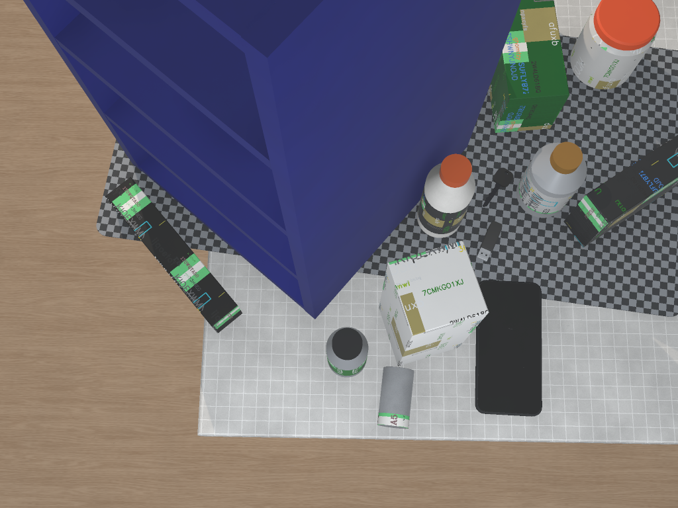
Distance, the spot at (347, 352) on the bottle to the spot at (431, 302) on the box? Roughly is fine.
13 cm or so.
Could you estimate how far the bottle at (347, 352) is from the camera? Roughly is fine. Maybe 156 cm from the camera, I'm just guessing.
Close to 82 cm.
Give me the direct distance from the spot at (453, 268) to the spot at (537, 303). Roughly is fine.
Around 22 cm.
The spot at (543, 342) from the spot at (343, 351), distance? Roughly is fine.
About 24 cm.
